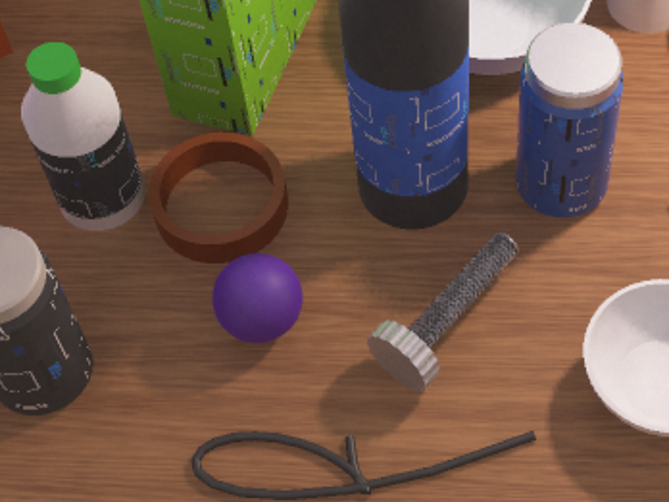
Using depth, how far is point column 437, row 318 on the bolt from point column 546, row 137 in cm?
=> 13.2 centimeters
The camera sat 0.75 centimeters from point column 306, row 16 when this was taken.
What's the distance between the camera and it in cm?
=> About 106.4 centimeters, going by the photo. Is 0.75 centimeters a typo?
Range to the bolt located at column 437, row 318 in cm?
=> 89.1 centimeters
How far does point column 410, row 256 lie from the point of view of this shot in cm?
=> 95.4 centimeters
